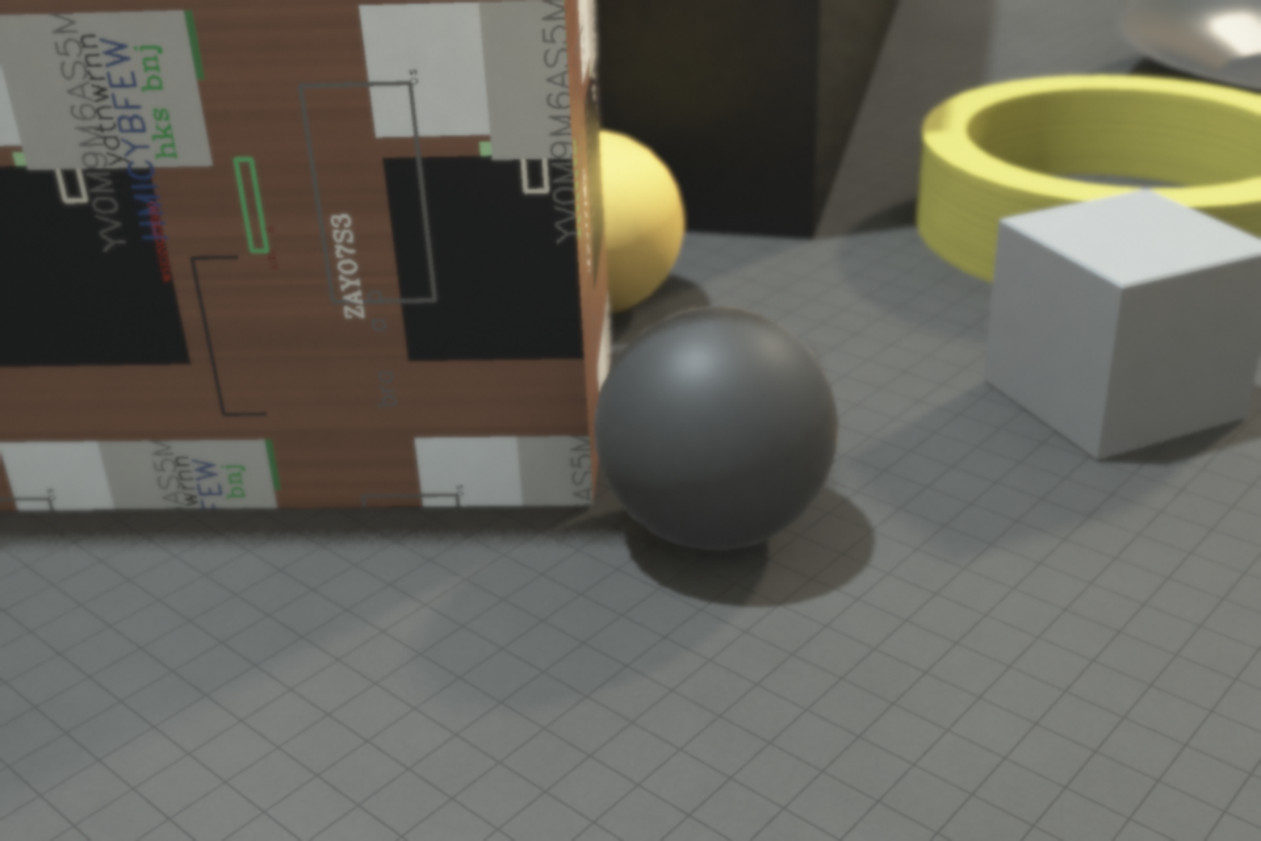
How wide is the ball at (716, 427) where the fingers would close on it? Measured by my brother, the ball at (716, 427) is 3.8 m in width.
I think there's been a mix-up: it looks like 3.8 cm, not 3.8 m.
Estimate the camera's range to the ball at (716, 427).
21.3 cm
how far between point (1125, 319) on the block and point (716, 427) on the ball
8 cm
